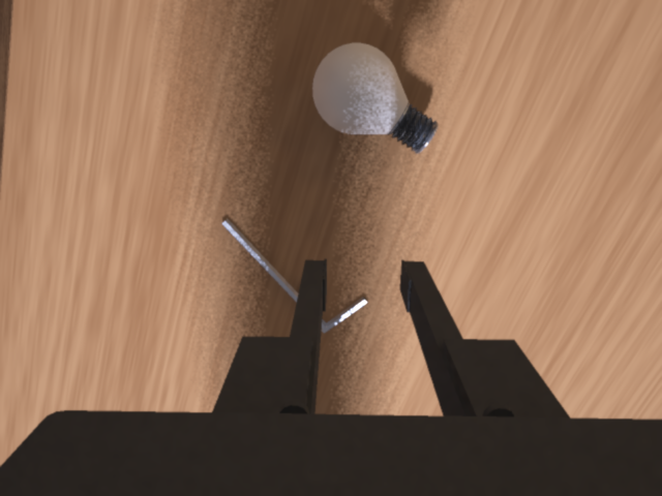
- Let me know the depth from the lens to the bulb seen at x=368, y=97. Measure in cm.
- 18.1 centimetres
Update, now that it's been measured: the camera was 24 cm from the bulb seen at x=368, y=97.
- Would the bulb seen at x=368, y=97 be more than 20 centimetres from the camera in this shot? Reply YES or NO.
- YES
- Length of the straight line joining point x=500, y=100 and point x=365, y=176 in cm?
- 9.6 centimetres
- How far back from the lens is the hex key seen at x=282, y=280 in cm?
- 32.8 centimetres
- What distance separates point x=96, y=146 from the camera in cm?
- 30.1 centimetres
